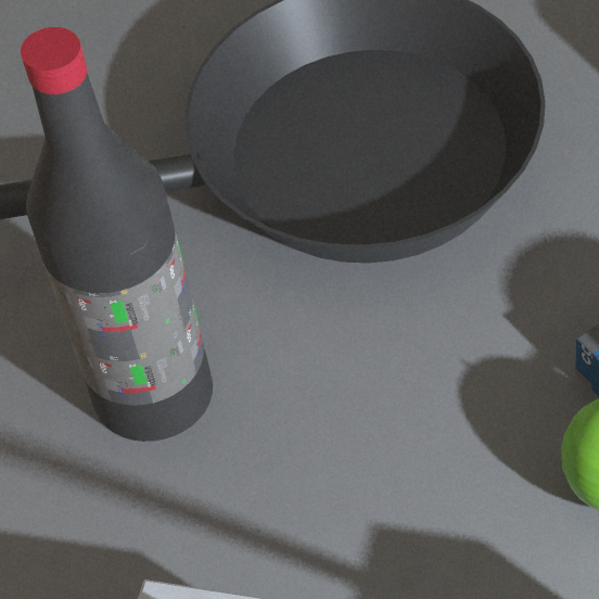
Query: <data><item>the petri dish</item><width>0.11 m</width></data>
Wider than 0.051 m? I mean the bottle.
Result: Yes.
